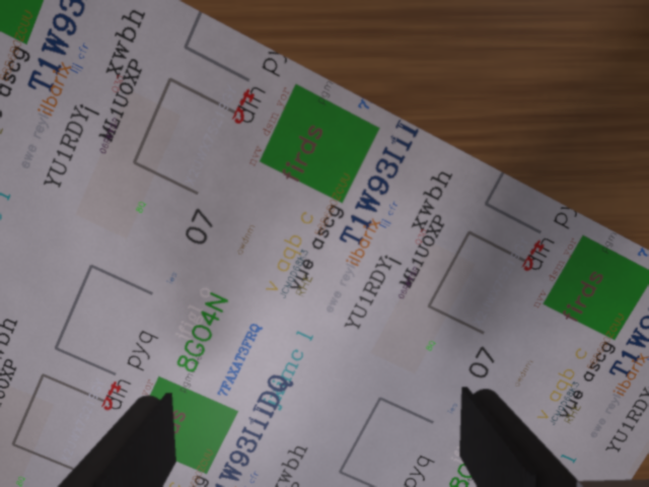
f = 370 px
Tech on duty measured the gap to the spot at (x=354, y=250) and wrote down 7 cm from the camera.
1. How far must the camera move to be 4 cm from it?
3 cm
